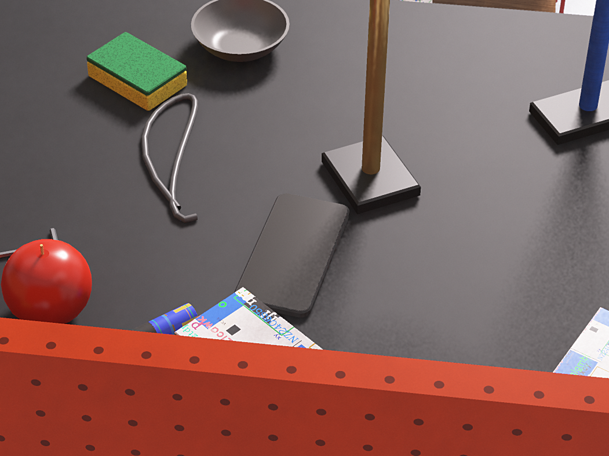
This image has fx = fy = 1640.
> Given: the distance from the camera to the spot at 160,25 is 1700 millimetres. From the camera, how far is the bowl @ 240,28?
The camera sees the bowl @ 240,28 at a depth of 1691 millimetres.
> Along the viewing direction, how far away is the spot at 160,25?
The z-distance from the camera to the spot at 160,25 is 1700 millimetres.
